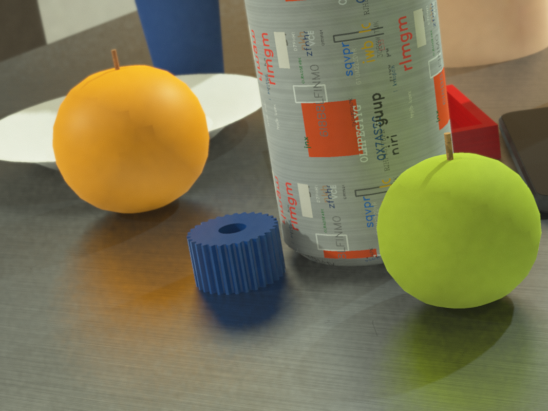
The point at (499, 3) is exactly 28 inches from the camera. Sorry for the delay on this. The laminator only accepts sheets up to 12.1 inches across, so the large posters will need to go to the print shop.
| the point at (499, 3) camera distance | 28 inches |
